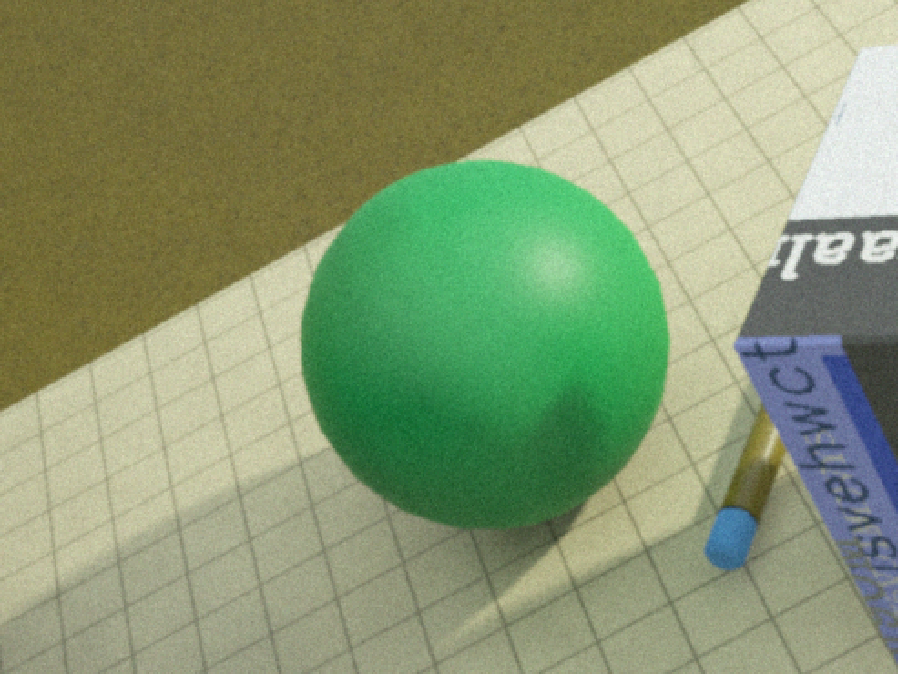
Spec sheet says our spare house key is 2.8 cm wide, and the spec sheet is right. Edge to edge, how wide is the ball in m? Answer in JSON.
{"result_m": 0.065}
